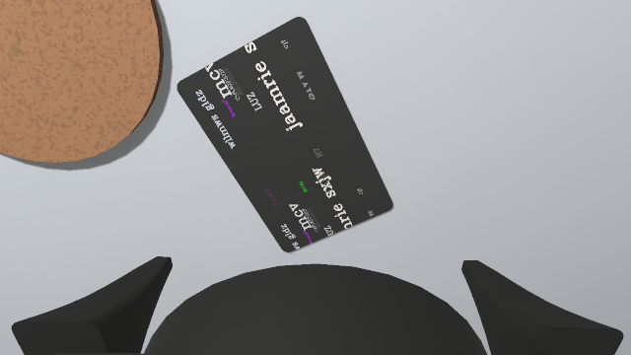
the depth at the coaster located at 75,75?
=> 13.6 centimetres
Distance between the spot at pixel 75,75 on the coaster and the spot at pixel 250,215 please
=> 8.4 centimetres
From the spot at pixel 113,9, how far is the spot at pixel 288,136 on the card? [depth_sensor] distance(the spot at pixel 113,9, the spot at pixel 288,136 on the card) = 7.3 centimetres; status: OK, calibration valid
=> 7.3 centimetres
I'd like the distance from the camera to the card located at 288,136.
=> 15 centimetres
